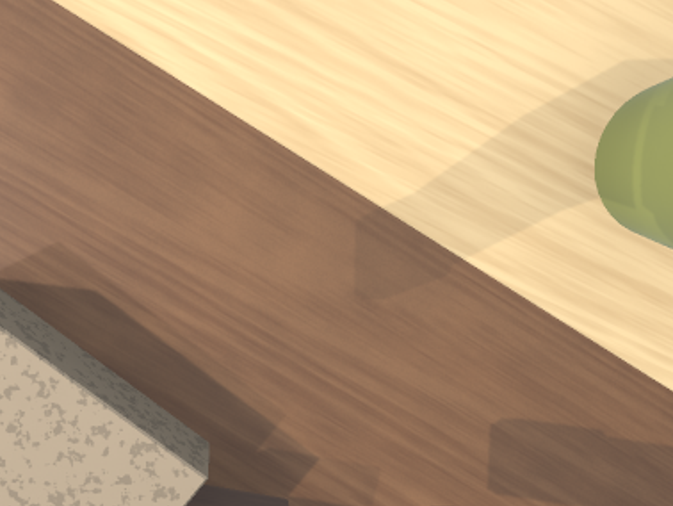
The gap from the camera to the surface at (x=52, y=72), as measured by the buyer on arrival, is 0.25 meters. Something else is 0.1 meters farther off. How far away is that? Going by the figure you gave, it's 0.35 meters.
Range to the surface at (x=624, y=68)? That's 0.28 meters.
